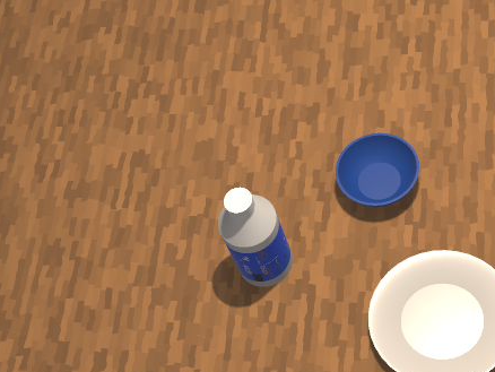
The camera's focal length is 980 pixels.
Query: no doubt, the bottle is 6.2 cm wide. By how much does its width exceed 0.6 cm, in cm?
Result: 5.6
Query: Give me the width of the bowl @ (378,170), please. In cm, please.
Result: 9.5
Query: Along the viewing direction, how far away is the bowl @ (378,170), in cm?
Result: 115.8
